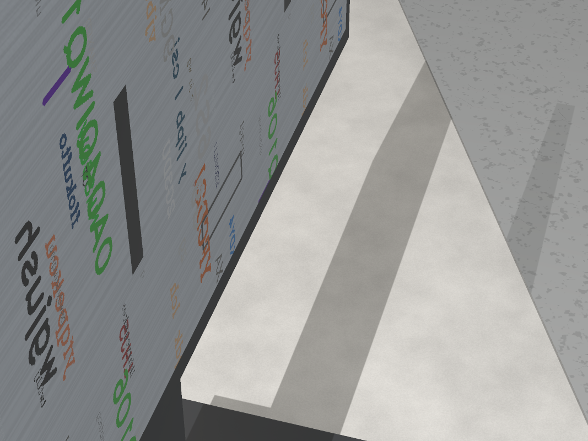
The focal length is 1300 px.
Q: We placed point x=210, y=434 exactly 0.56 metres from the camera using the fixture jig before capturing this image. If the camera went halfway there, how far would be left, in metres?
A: 0.28 metres
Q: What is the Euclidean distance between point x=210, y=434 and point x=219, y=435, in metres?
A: 0.004 metres
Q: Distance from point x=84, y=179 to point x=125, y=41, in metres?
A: 0.037 metres
